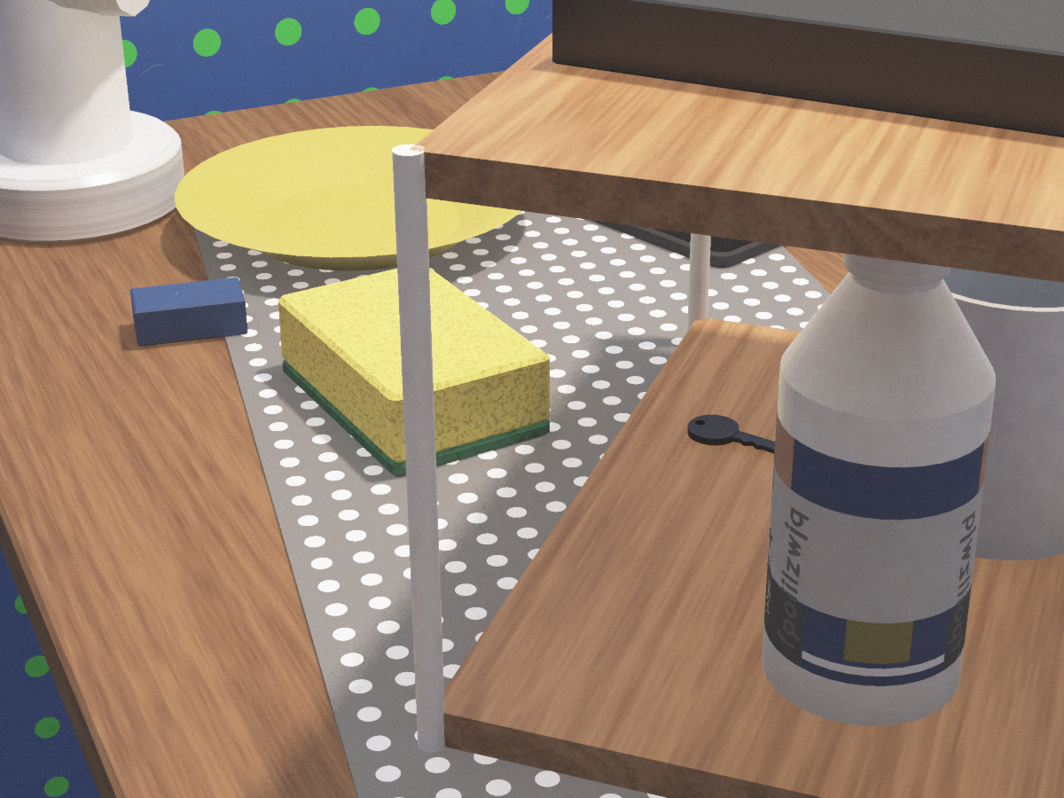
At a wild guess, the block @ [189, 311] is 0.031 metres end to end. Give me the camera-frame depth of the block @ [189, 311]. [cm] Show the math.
True span ≈ 5.0 cm
Edges: (133, 317), (245, 305)
Span in the image = √((245 − 133)² + (317 − 305)²) = 113 px
Focal length ≈ 1870 px
Distance from the camera = focal length × true span / span in the image = 1870 × 5.0 / 113 = 82.7 cm
